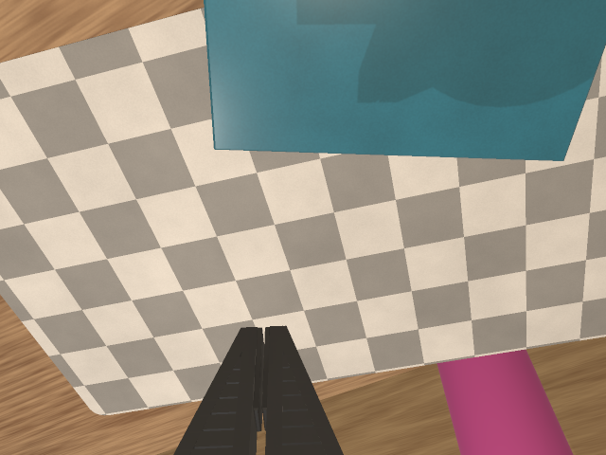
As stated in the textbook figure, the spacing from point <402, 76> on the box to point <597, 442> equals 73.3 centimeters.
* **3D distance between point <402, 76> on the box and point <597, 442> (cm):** 73.3
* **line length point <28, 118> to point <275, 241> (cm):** 19.4
